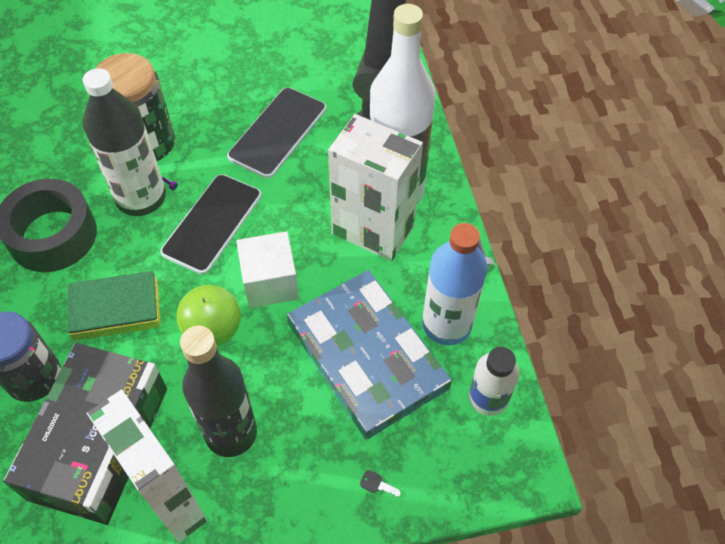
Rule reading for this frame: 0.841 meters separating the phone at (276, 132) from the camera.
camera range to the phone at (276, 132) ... 0.841 meters.
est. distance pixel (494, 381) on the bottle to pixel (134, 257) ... 0.357 meters.
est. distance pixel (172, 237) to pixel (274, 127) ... 0.164 meters.
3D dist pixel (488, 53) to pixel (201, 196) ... 1.191 meters.
